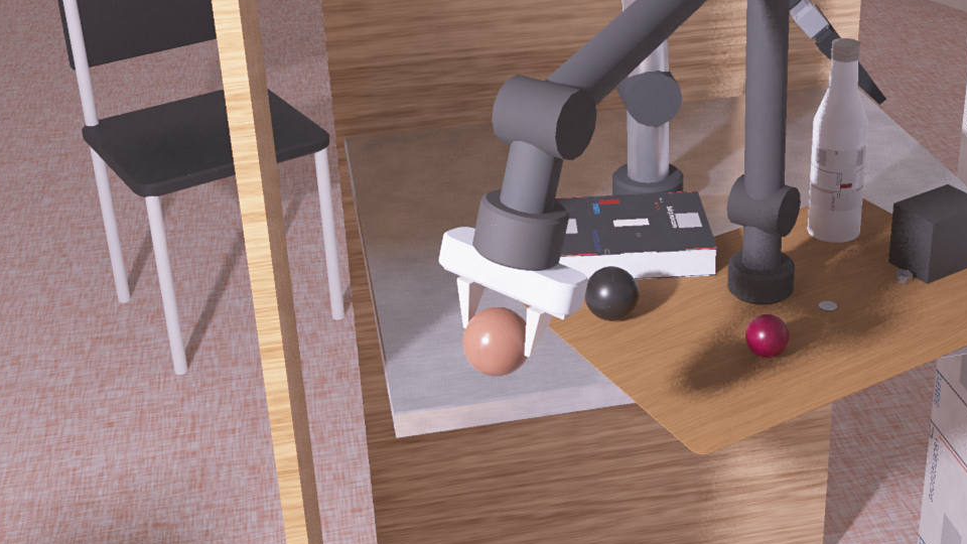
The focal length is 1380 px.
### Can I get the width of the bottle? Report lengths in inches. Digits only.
2.3

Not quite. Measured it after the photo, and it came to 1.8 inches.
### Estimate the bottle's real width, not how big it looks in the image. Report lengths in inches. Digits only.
1.8

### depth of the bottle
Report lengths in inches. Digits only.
47.3

